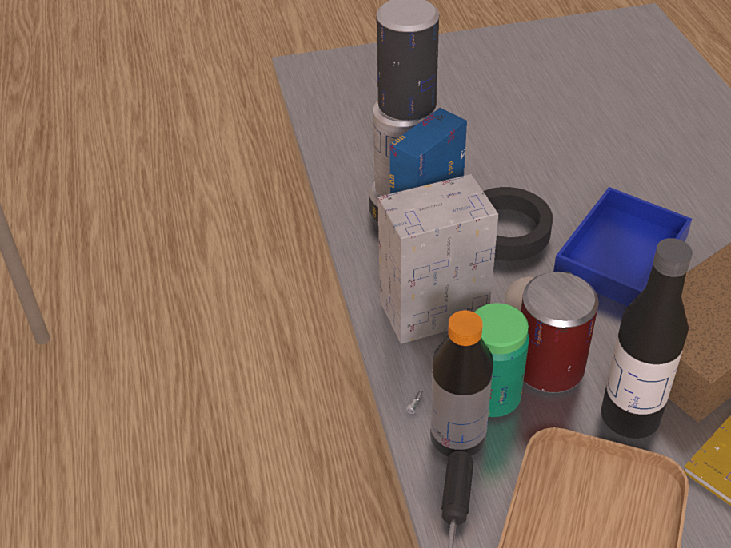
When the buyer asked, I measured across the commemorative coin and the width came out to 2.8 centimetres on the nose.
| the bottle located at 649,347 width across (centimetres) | 5.7 |
